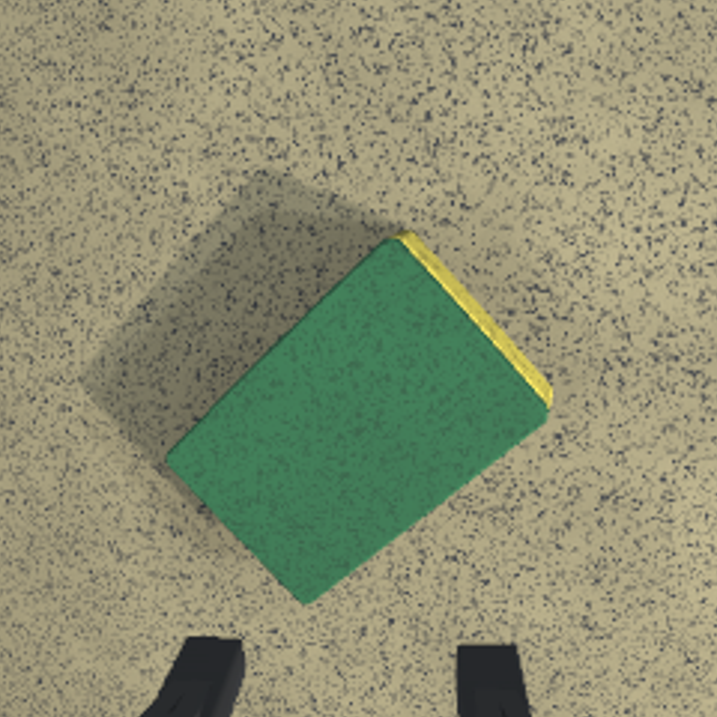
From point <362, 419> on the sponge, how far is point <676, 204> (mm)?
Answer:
approximately 105 mm
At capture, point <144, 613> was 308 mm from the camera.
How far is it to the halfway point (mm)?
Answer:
154 mm
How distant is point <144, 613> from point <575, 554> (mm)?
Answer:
approximately 160 mm
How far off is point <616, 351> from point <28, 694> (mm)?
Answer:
approximately 281 mm
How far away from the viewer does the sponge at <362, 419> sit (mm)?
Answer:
approximately 238 mm
